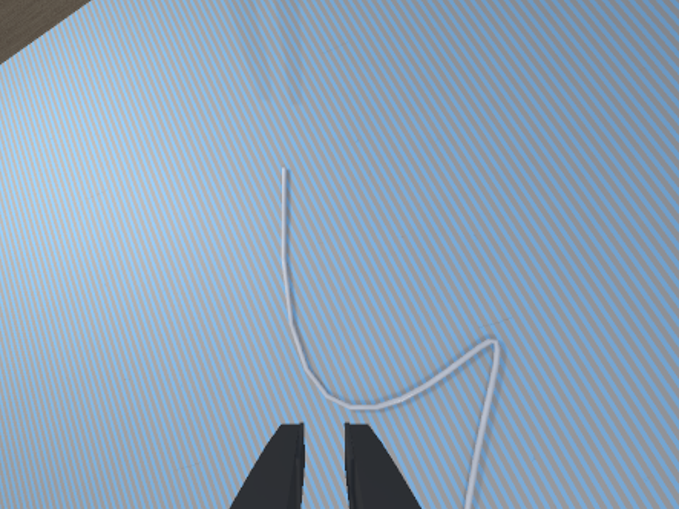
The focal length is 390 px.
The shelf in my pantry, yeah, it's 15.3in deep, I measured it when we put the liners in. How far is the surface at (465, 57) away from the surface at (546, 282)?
around 9.3in

